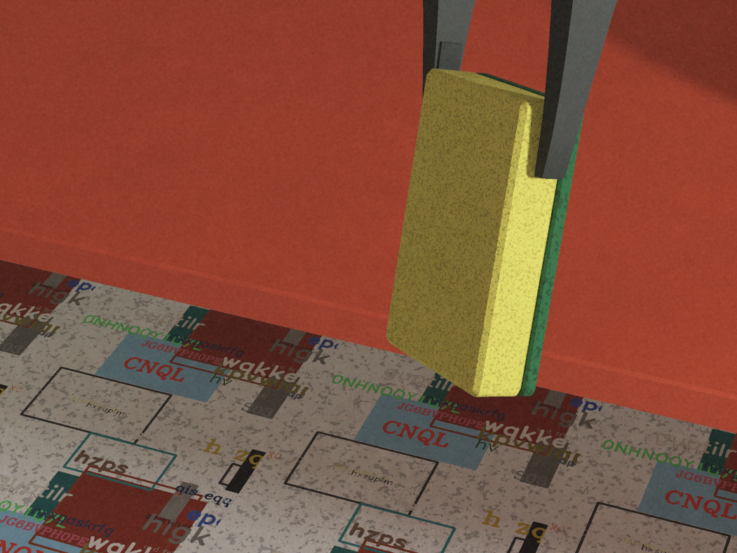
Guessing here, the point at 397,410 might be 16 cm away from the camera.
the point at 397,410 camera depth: 211.6 cm
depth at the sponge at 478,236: 68.7 cm
